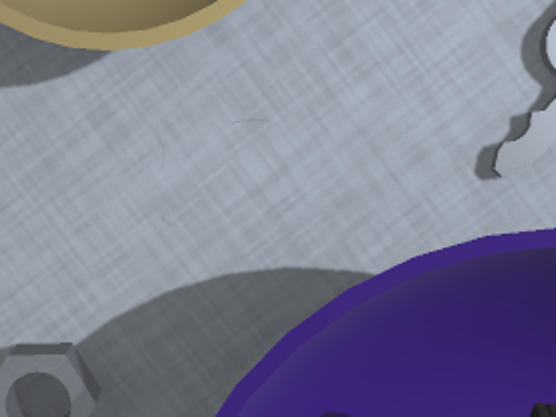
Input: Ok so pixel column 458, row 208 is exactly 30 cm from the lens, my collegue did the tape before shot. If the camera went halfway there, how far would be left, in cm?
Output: 15 cm
